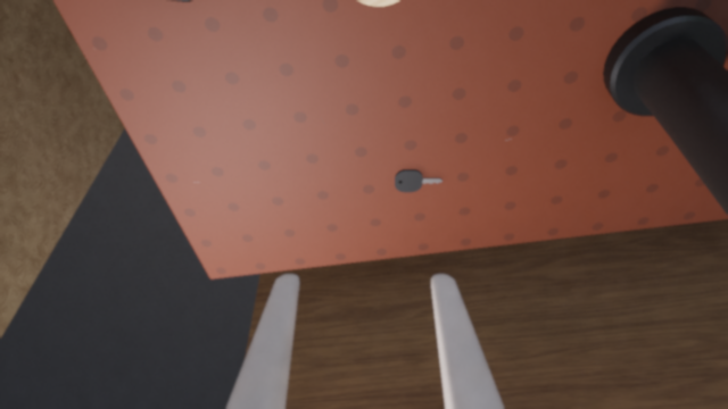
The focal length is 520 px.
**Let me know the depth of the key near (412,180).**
About 51.8 cm

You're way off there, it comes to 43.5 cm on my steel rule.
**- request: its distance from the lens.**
43.5 cm

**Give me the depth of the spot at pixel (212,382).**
About 172.2 cm

